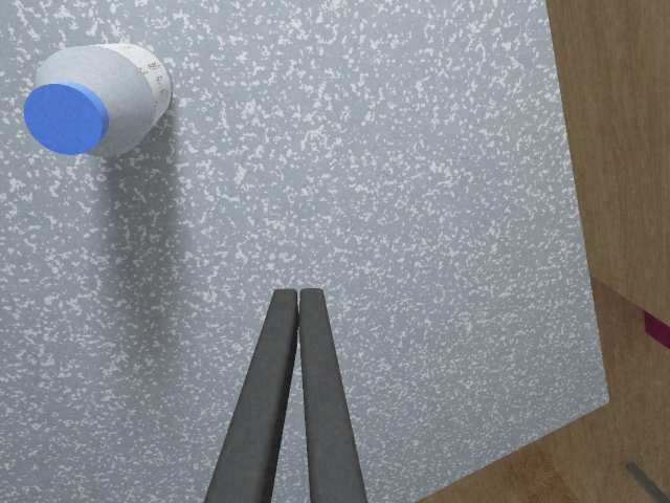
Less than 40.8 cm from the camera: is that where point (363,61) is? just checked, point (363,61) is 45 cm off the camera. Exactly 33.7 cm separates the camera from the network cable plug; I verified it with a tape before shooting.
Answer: Nope.
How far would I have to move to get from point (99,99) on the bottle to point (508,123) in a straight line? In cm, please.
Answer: I get 44.1 cm.
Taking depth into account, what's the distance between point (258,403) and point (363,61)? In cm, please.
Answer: Straight line: 39.9 cm.
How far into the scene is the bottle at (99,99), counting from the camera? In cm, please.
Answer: 24.6 cm from the camera.
